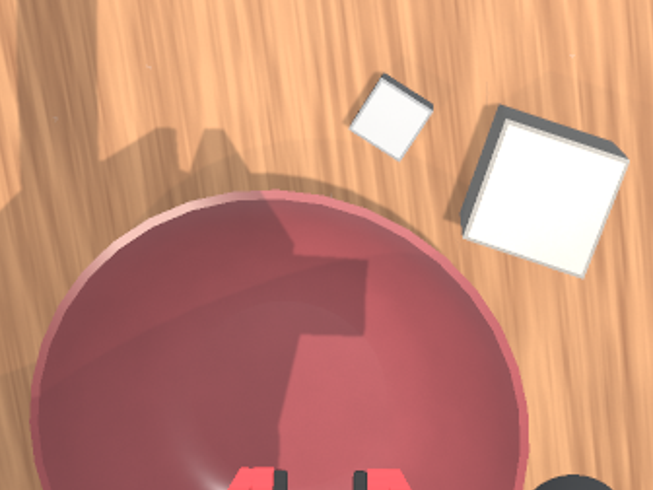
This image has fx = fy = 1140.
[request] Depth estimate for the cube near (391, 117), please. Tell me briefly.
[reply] Along the camera's viewing axis, the cube near (391, 117) is 38.1 cm out.
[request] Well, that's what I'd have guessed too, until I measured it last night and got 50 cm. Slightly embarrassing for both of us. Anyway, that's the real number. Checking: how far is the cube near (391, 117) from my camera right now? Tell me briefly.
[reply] The cube near (391, 117) is at a depth of 50 cm.
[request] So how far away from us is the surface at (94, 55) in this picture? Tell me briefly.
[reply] Seen from the camera, the surface at (94, 55) lies at a depth of 53.3 cm.
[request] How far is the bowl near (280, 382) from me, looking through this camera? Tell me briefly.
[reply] The depth of the bowl near (280, 382) is 55.8 cm.
